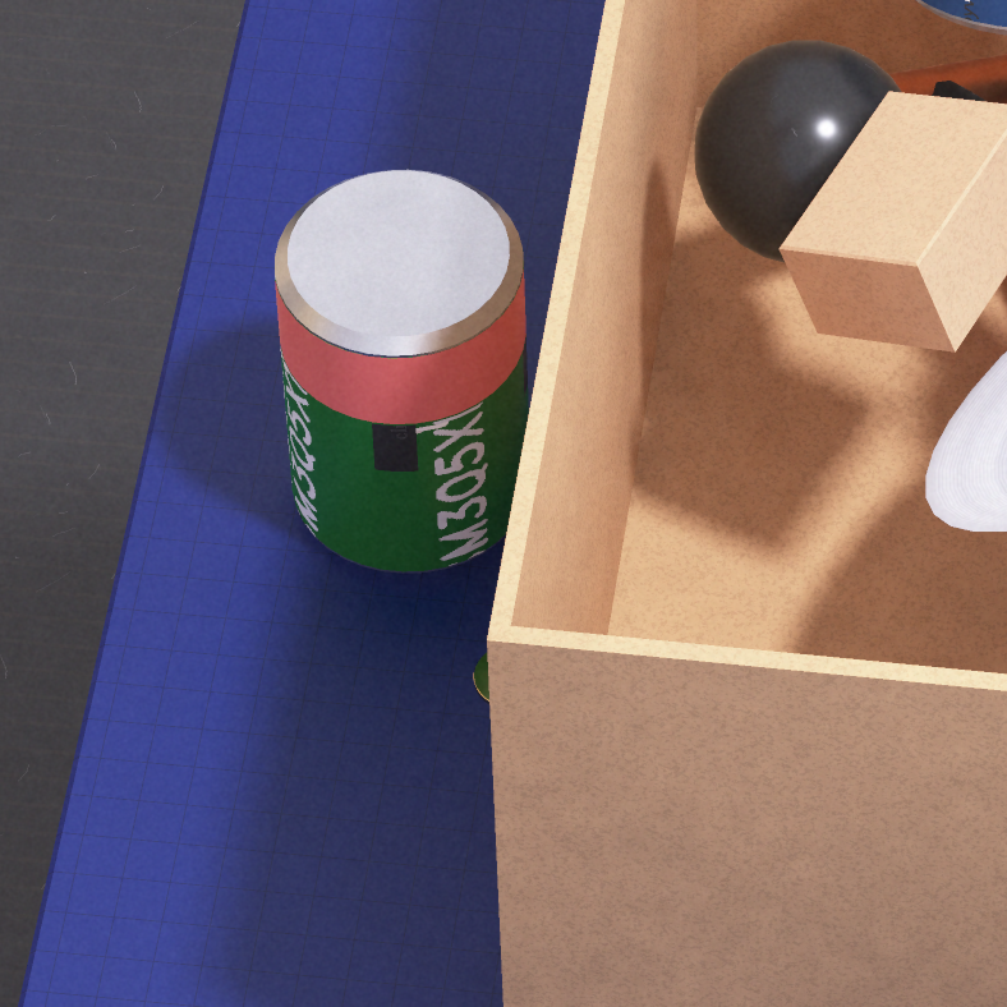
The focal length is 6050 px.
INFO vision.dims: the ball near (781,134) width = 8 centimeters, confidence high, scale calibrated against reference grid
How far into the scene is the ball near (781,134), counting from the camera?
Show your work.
Real size = 8.0 cm (as stated)
Edges: (717, 220), (839, 44)
Size in the image = √((839 − 717)² + (220 − 44)²) = 214 px
Distance from the camera = focal length × real size / size in the image = 6050 × 8.0 / 214 = 226.2 cm
